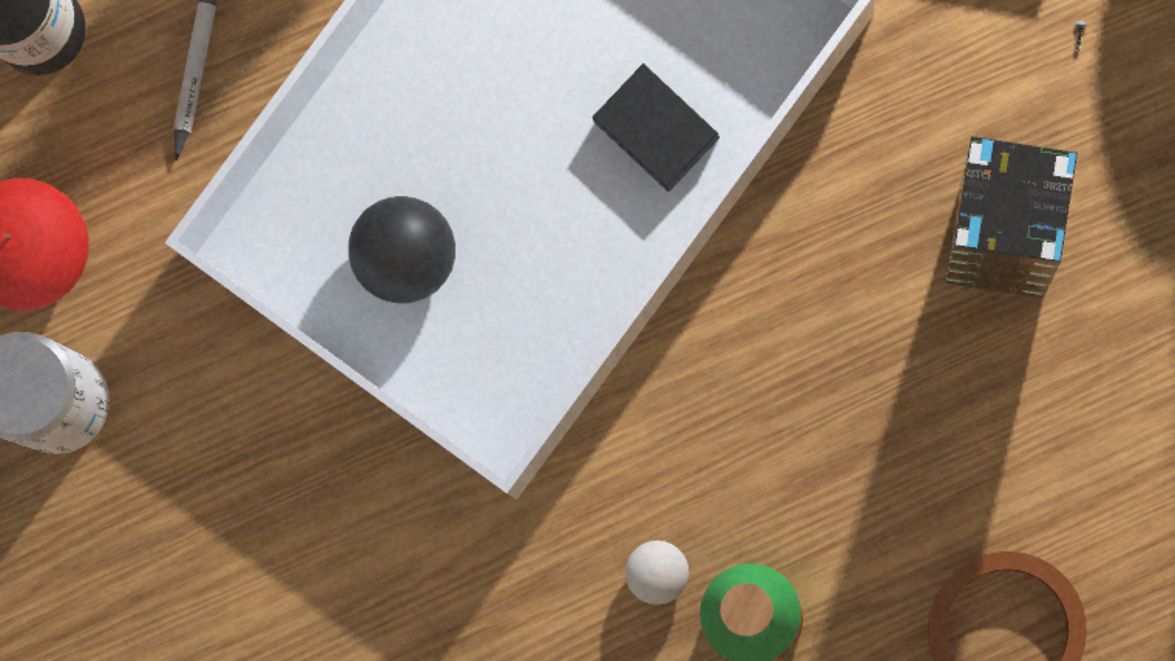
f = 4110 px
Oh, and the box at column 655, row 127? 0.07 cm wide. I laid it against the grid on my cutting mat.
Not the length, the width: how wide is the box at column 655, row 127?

About 0.07 m, going by the photo. Is 0.07 cm a typo?

